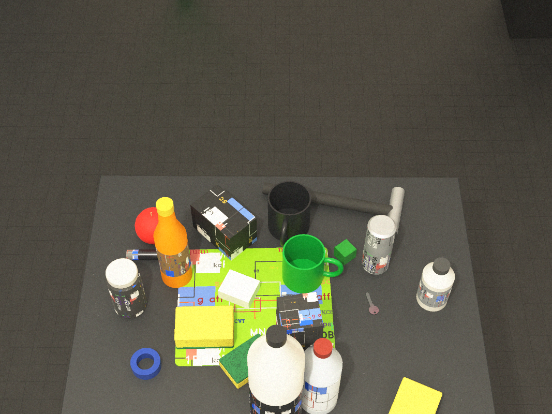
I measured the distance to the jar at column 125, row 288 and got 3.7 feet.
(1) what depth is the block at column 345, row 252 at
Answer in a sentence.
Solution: Measured from the camera, the block at column 345, row 252 is 4 feet away.
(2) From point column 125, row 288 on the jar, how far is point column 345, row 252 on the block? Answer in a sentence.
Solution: The vector from point column 125, row 288 on the jar to point column 345, row 252 on the block has a length of 1.1 feet.
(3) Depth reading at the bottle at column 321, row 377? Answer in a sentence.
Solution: In camera coordinates, the bottle at column 321, row 377 has a depth of 3.4 feet.
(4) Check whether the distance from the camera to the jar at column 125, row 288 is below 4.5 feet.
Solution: Yes.
